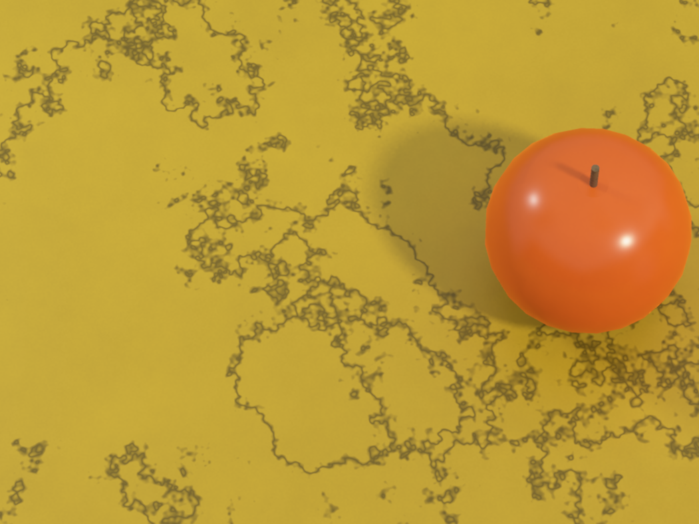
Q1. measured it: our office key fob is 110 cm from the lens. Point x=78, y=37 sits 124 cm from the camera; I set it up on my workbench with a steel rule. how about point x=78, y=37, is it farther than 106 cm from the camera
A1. Yes

